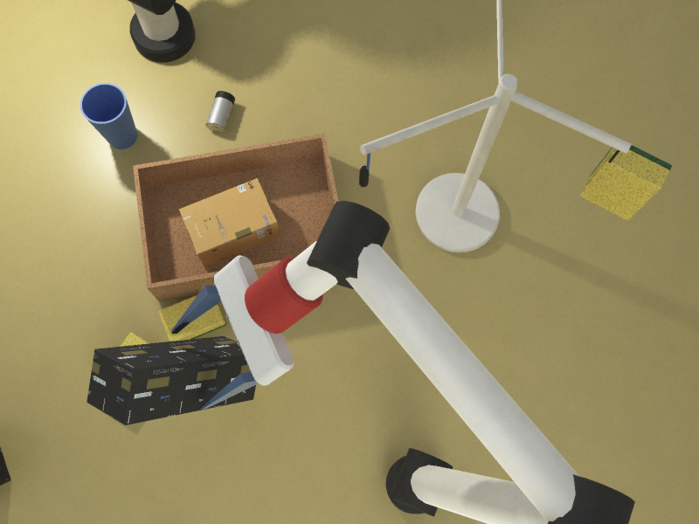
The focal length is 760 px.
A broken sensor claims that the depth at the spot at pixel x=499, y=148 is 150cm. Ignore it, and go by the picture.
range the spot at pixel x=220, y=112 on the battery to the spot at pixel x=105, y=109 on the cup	18.4cm
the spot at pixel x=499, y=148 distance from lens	126.8cm
